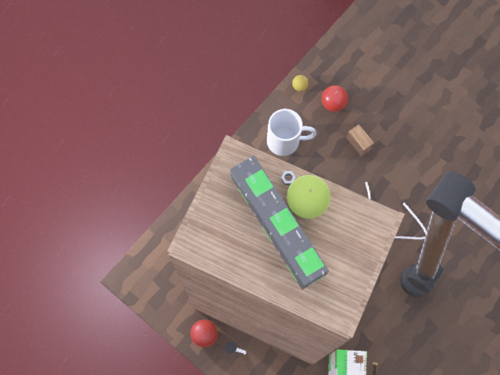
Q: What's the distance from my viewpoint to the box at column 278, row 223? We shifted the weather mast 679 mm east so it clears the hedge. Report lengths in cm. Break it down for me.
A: Real span ≈ 4.7 cm
Edges: (264, 230), (291, 213)
Span in pixels = √((291 - 264)² + (230 - 213)²) = 32 px
Focal length ≈ 750 px
Distance from the camera = focal length · real span / span in pixels = 750 · 4.7 / 32 = 110.2 cm
